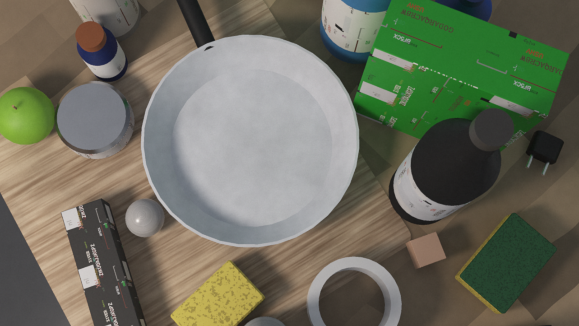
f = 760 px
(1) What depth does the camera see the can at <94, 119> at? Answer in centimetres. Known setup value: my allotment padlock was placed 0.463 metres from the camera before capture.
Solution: 85
